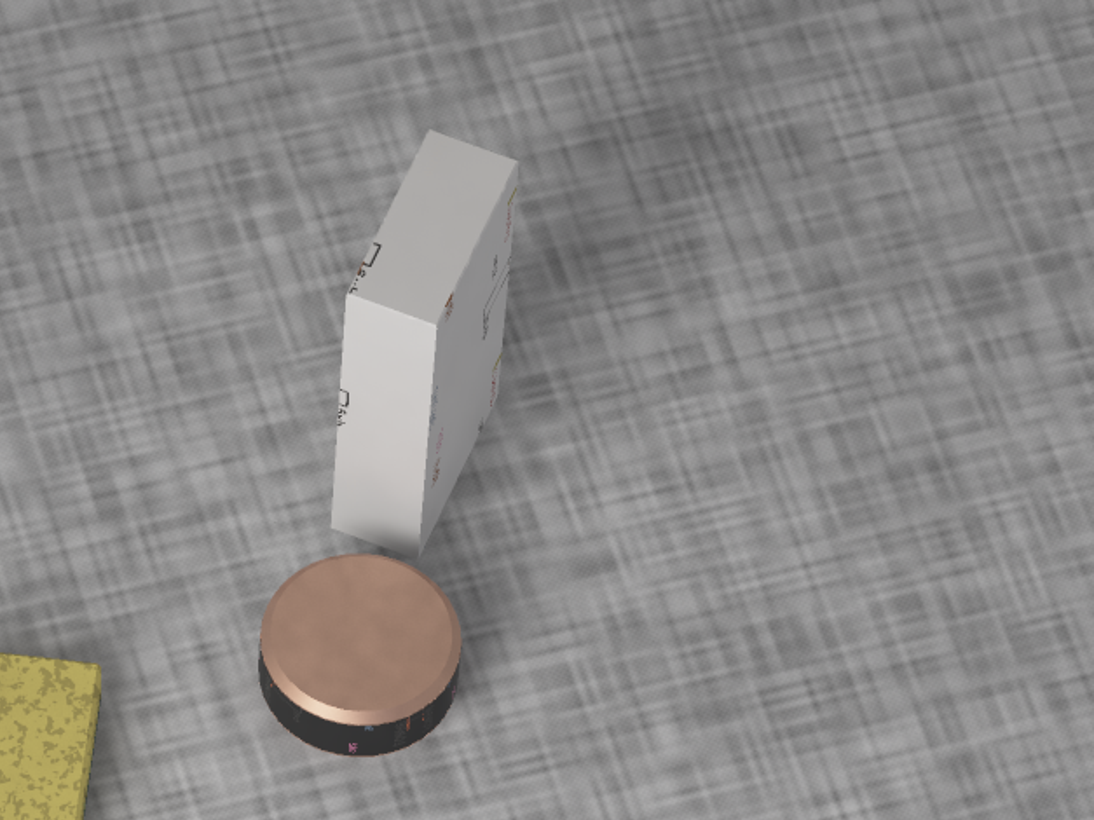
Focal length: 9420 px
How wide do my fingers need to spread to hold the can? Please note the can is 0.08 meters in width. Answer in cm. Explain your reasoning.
Real size ≈ 8.0 cm (given)
No estimate is needed, so the answer is 8.0 cm.
